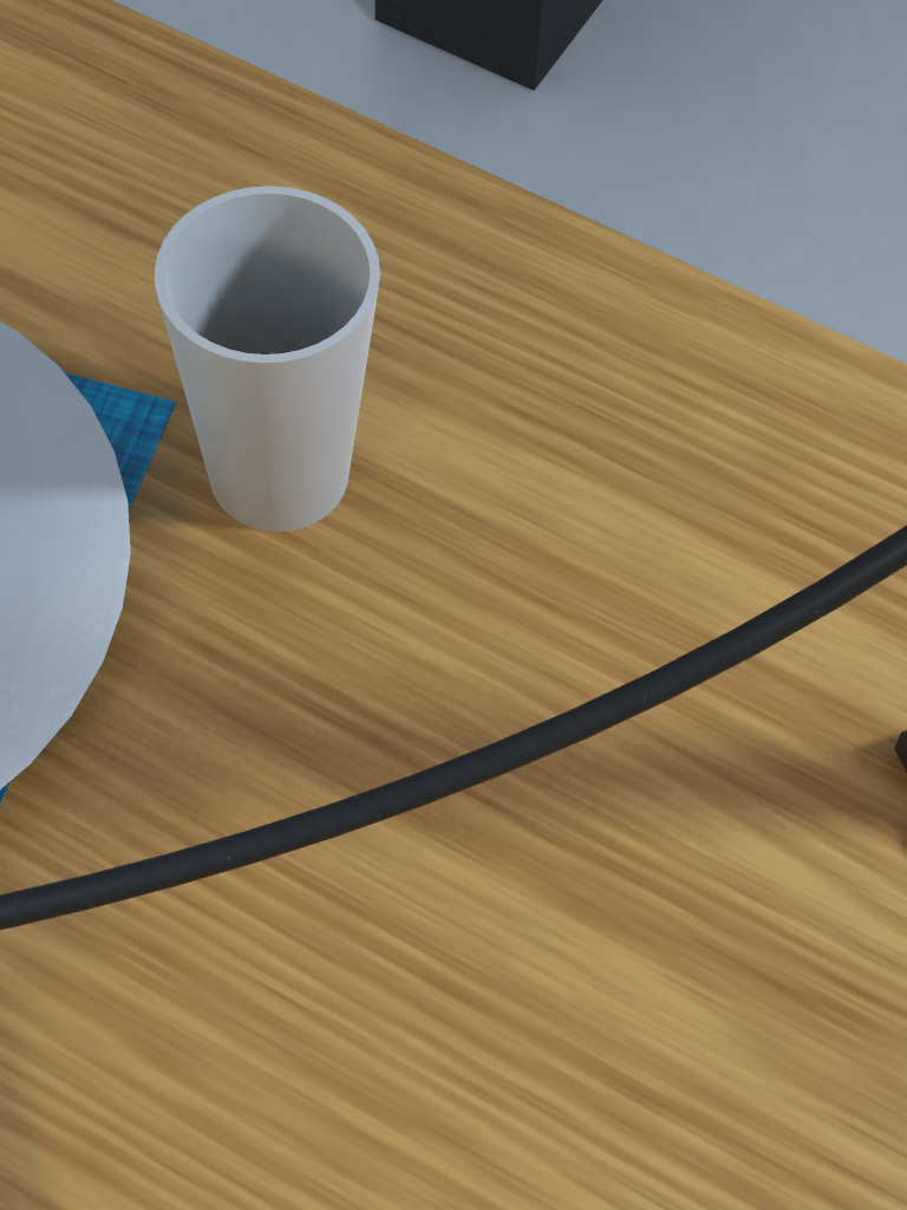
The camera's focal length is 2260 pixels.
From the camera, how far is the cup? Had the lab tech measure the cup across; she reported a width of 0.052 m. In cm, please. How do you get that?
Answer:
Actual size ≈ 5.2 cm, as given
Opposite edges: (182, 383), (370, 330)
Apparent size = √((370 − 182)² + (383 − 330)²) = 195 px
Depth = focal length × actual size ÷ apparent size = 2260 × 5.2 ÷ 195 = 60.3 cm
